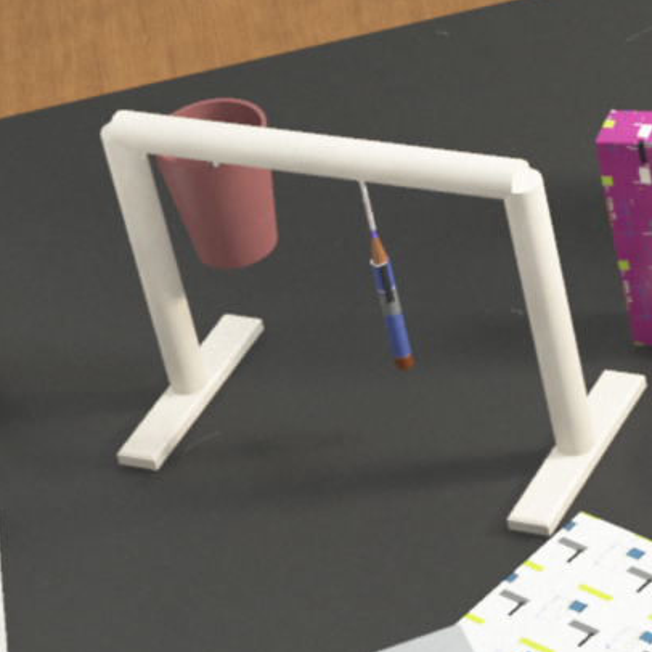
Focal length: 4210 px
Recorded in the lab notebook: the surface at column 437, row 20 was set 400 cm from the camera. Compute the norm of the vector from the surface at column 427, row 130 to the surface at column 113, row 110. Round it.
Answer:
As the crow flies, the surface at column 427, row 130 to the surface at column 113, row 110 is 32 cm.
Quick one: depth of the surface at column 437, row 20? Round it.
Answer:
The camera is separated from the surface at column 437, row 20 by 400 cm.
